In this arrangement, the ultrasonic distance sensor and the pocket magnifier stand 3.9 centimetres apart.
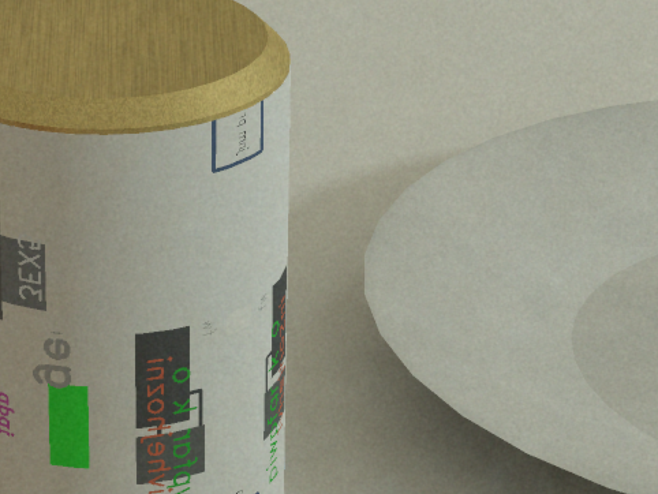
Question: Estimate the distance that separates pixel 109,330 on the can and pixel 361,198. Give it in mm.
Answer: 249 millimetres

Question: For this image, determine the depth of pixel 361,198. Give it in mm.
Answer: 740 millimetres

